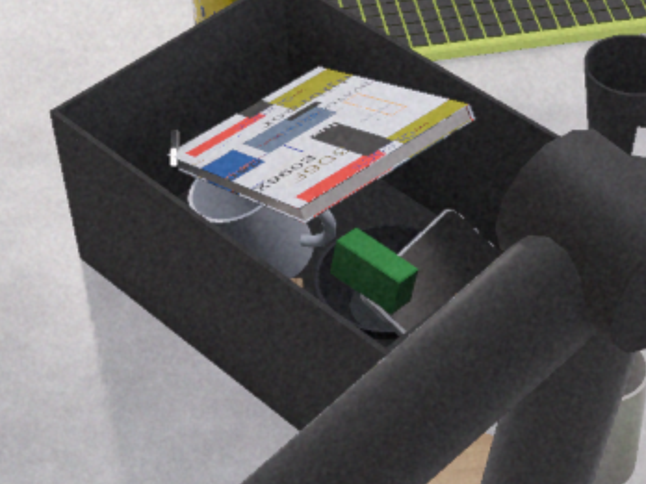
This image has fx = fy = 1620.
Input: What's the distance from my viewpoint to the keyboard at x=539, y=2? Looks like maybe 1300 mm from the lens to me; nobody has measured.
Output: 1649 mm
